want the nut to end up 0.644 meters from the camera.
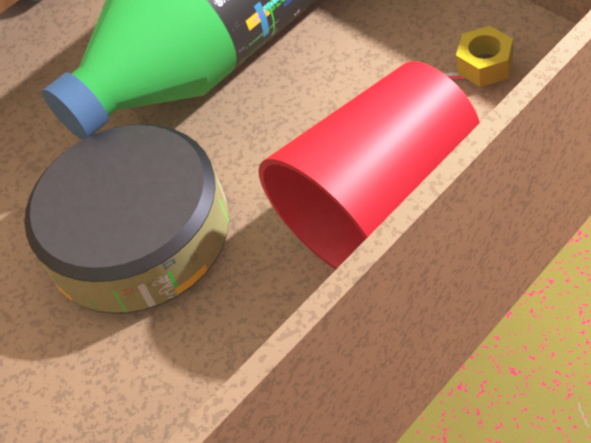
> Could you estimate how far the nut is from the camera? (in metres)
Roughly 0.526 meters from the viewpoint.
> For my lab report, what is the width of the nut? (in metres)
That'd be about 0.027 meters.
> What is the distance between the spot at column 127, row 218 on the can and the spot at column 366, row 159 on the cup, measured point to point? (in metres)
Roughly 0.11 meters in a straight line.
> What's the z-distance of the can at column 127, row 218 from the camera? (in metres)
It's roughly 0.447 meters from the lens.
